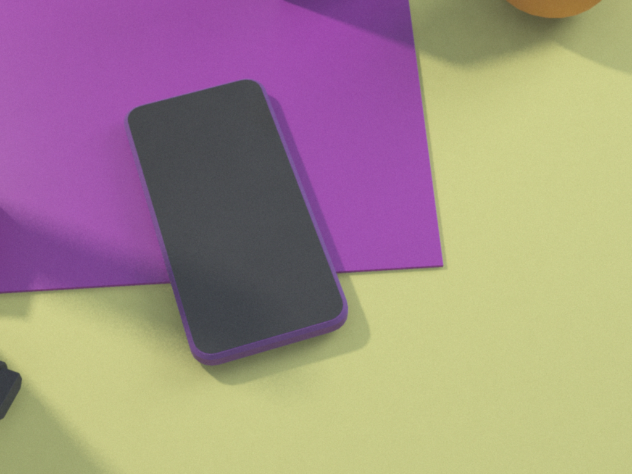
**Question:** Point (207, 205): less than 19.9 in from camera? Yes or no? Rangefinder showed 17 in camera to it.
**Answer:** Yes.

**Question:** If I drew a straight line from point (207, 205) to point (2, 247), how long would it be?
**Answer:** Around 2.8 in.

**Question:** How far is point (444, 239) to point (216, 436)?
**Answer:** Around 4.1 in.

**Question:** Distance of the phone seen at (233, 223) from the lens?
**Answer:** Around 16.8 in.

